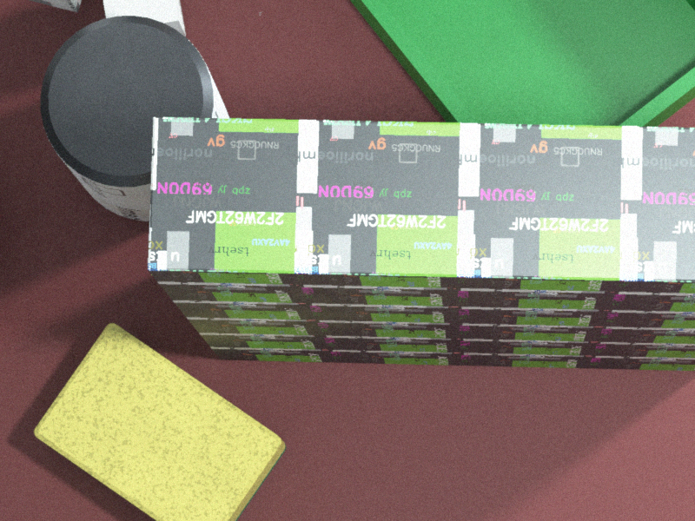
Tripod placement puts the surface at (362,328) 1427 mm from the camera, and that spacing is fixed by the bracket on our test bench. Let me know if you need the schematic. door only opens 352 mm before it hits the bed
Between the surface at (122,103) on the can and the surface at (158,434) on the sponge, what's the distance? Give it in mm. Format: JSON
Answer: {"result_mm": 171}
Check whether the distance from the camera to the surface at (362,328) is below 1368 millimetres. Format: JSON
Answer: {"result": false}
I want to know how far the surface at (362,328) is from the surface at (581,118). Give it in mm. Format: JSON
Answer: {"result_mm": 227}
